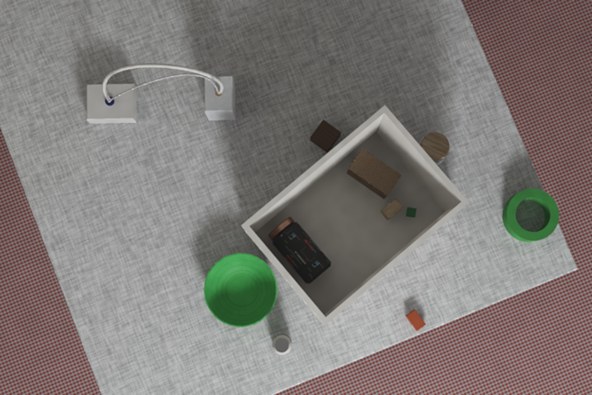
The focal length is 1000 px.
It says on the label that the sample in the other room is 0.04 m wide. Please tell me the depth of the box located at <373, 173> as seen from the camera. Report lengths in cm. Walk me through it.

Real span ≈ 6.4 cm
Opposite edges: (365, 186), (381, 161)
Span in the image = sqrt((381 - 365)^2 + (186 - 161)^2) = 30 px
Distance = focal length * real span / span in the image = 1000 * 6.4 / 30 = 213.3 cm
